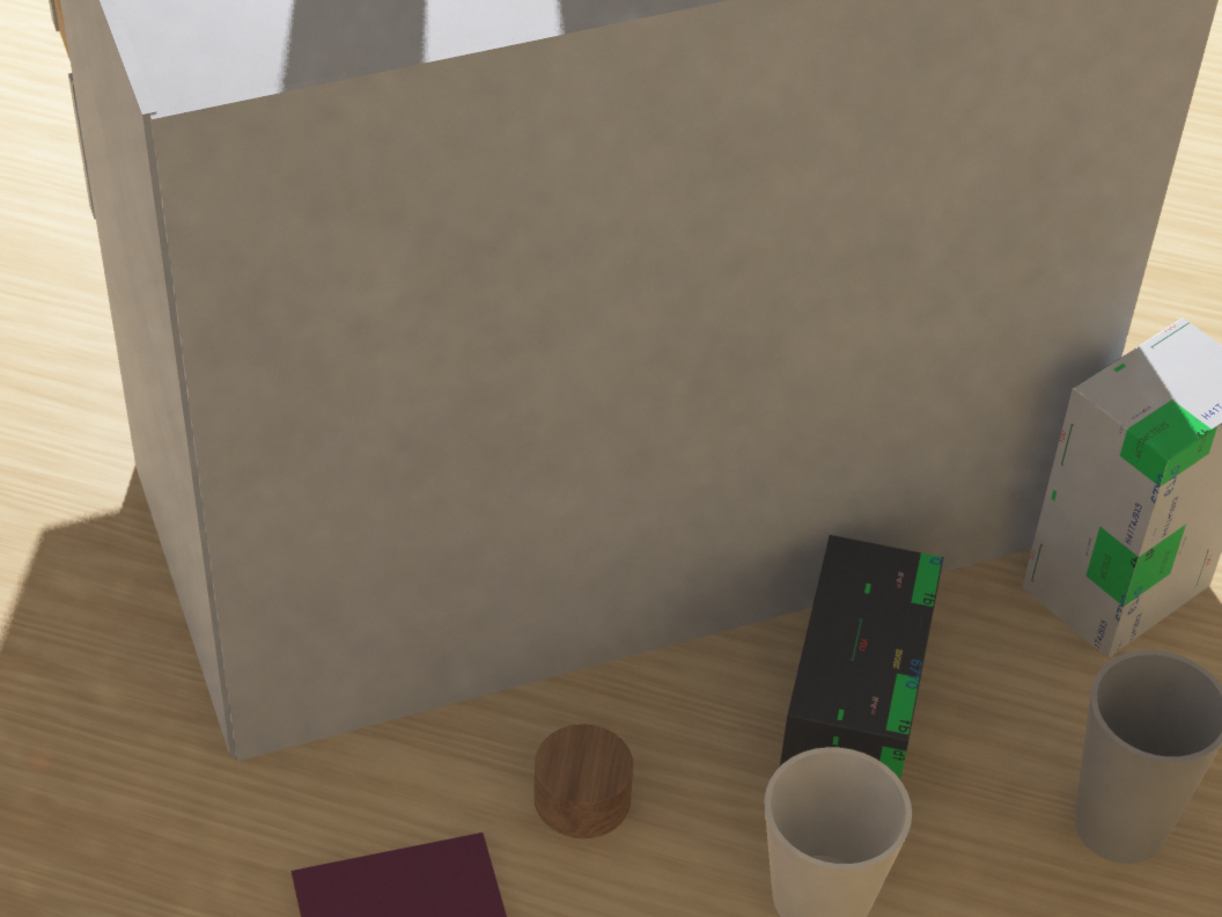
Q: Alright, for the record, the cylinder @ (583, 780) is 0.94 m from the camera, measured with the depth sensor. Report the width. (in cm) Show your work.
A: Depth = 94.0 cm (as stated)
Edges: (535, 781), (631, 781)
Size in pixels = 631 - 535 = 96 px
Focal length ~ 2450 px
Actual size = depth * size in pixels / focal length = 94.0 * 96 / 2450 = 3.7 cm
